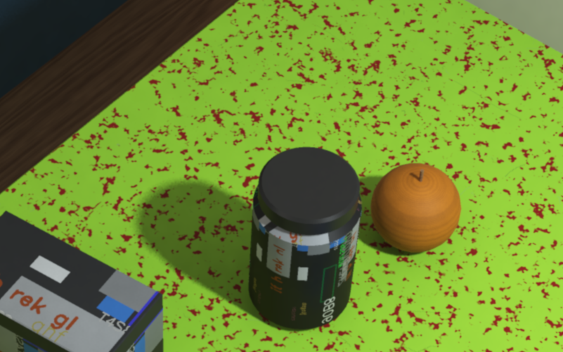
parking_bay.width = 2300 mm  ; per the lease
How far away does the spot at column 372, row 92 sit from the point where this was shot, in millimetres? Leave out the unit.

1254

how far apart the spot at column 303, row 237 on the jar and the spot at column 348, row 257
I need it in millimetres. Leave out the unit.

46

